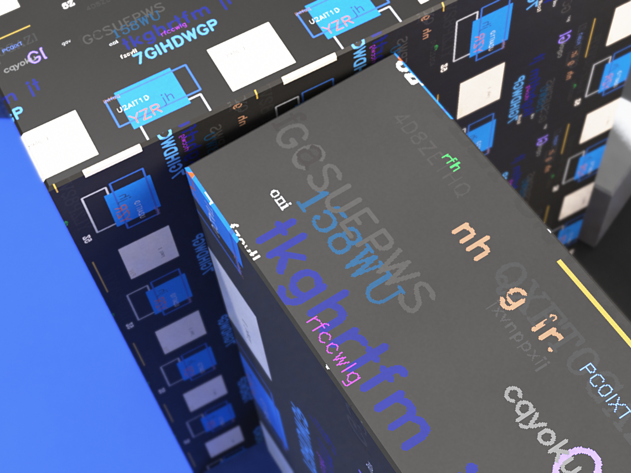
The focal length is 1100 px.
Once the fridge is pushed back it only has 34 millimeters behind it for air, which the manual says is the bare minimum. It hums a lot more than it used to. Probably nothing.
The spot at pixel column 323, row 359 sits 228 millimeters from the camera.
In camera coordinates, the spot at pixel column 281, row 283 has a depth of 237 millimeters.
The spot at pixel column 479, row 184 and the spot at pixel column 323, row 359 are 54 millimeters apart.
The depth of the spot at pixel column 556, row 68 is 314 millimeters.
